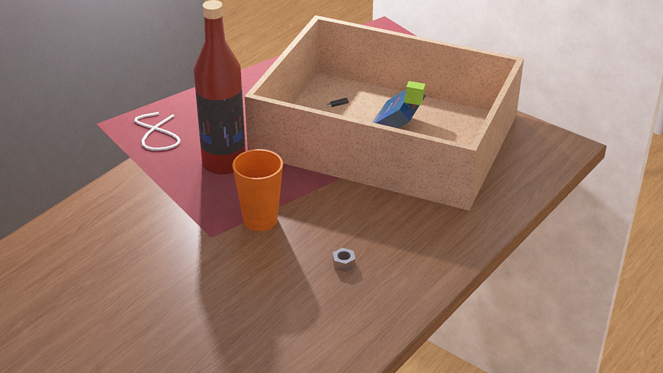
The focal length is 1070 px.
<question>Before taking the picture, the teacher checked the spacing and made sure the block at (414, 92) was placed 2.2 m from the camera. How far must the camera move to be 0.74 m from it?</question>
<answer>1.46 m.</answer>
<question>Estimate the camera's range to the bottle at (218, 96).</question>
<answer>2.05 m.</answer>
